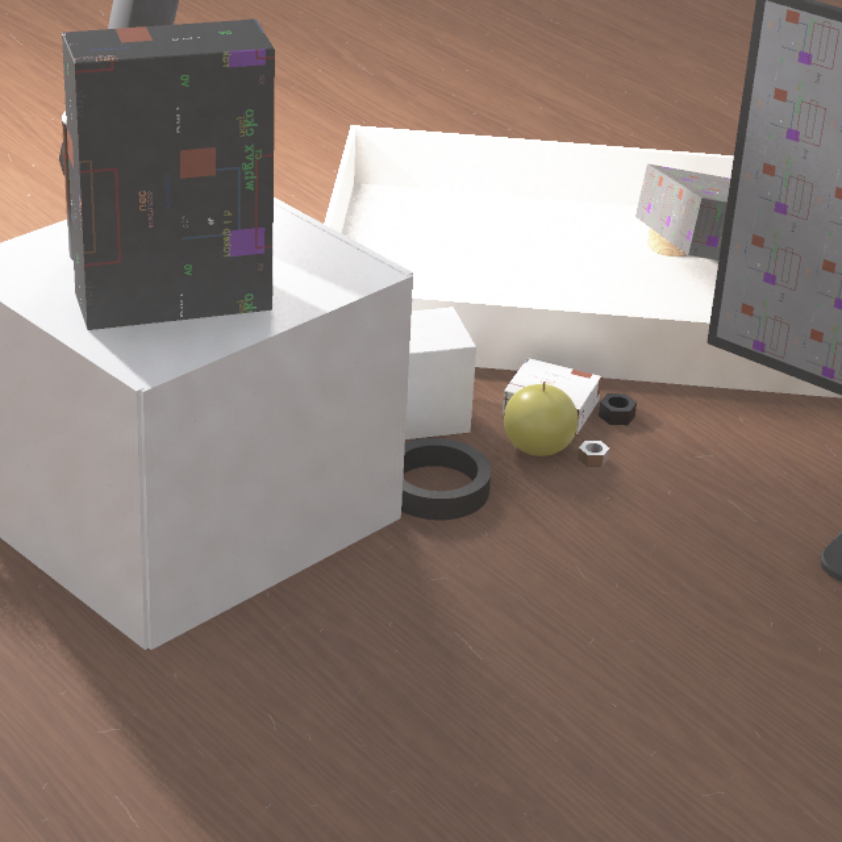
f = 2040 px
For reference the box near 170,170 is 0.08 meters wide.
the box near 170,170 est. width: 0.08 meters
